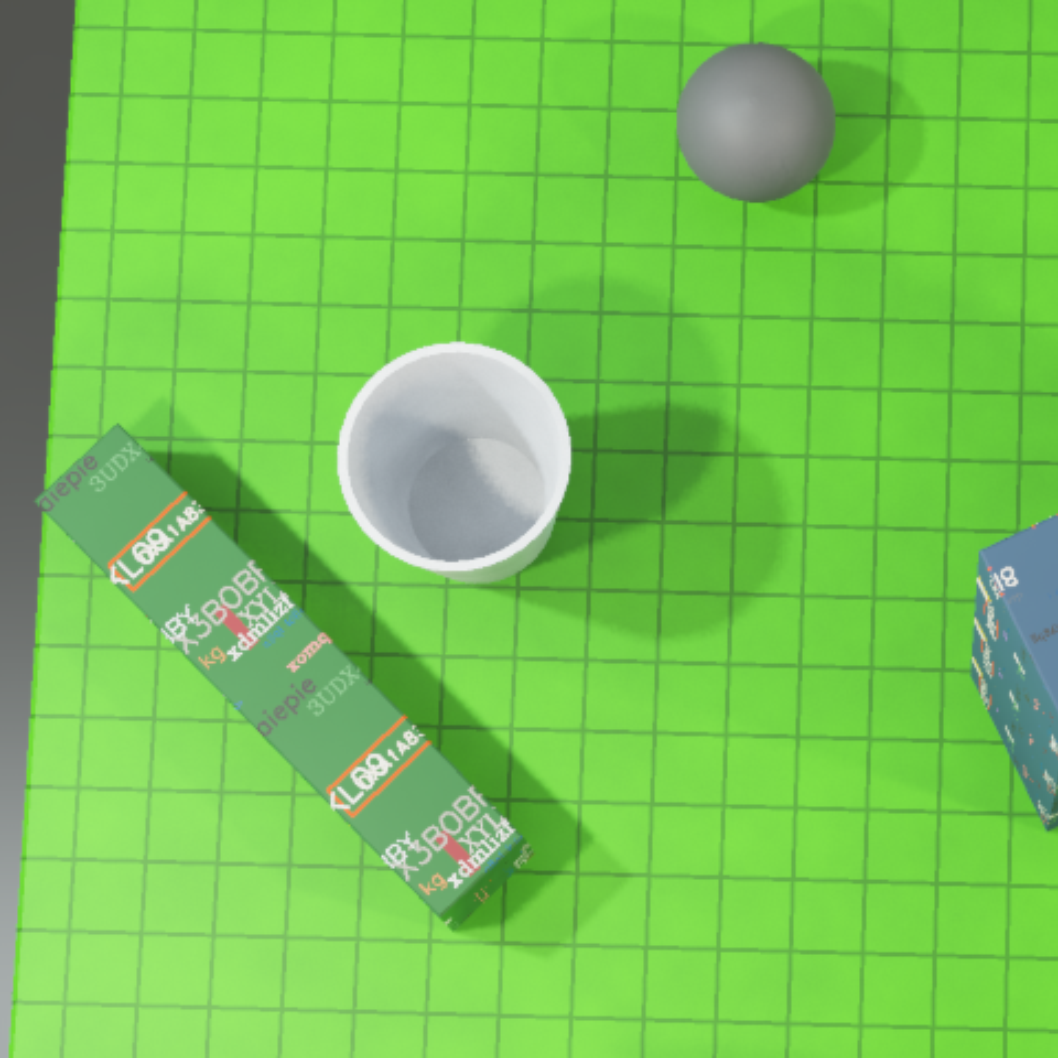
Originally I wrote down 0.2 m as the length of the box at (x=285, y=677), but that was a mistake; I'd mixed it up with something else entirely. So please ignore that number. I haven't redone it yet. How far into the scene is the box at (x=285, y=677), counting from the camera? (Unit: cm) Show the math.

Physical size ≈ 19.7 cm
Endpoints: (76, 463), (495, 891)
Apparent size = √((495 − 76)² + (891 − 463)²) = 599 px
Focal length ≈ 4730 px
Depth = focal length × physical size ÷ apparent size = 4730 × 19.7 ÷ 599 = 155.6 cm
